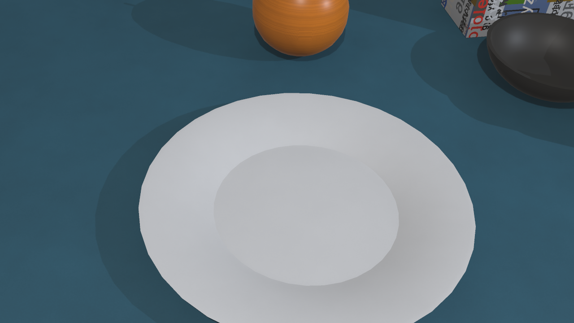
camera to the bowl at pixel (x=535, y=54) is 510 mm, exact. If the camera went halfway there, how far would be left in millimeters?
255
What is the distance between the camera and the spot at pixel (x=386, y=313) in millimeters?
315
